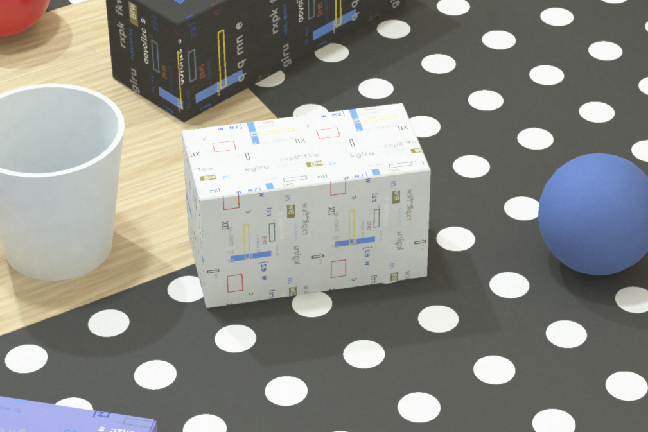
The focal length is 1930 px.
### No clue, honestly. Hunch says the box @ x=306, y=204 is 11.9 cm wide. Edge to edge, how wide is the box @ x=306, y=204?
13.3 cm.

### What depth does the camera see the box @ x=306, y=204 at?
101 cm.

